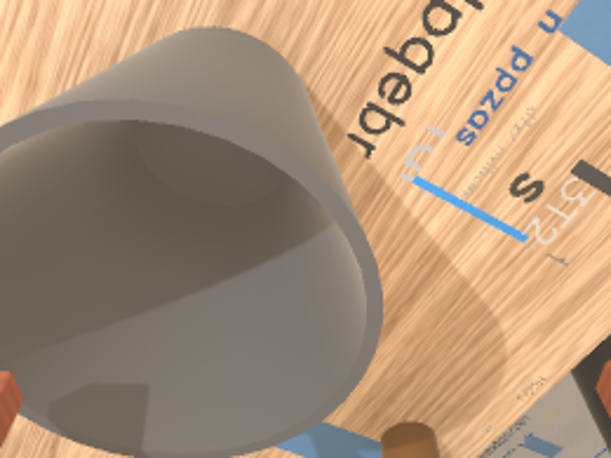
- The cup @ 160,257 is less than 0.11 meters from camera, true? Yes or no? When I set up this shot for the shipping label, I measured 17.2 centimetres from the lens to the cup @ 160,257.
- No.
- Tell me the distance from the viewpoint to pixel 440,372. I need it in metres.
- 0.239 meters.
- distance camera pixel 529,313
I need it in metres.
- 0.223 meters.
